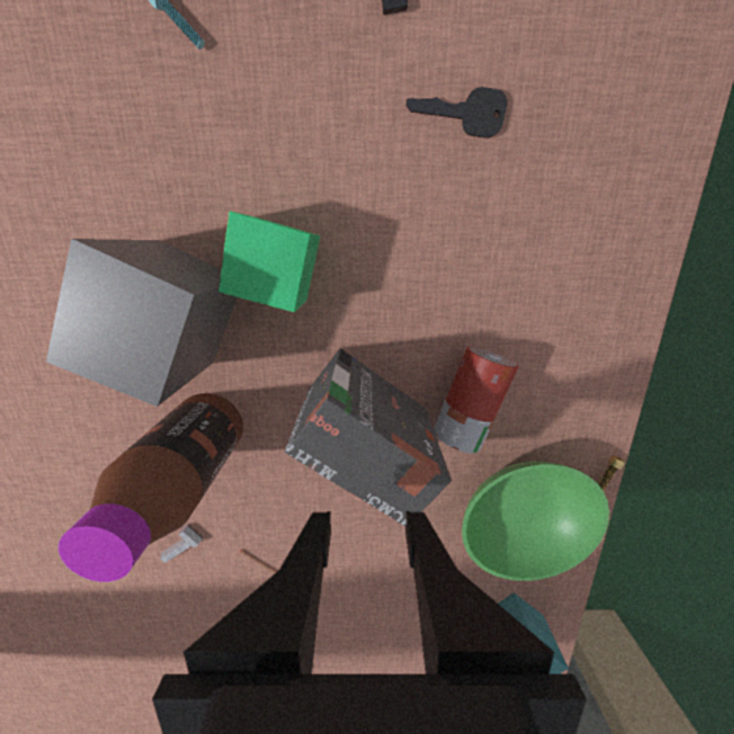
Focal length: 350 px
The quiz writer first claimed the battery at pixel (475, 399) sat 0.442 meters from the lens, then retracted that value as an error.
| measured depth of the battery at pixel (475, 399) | 0.213 meters |
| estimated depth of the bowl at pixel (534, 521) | 0.278 meters |
